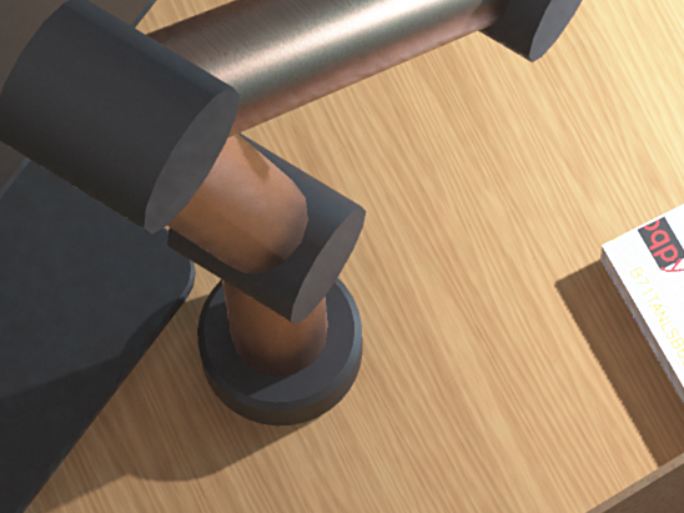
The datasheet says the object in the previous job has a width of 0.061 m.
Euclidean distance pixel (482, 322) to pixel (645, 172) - 0.13 m
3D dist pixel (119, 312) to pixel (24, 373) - 0.06 m
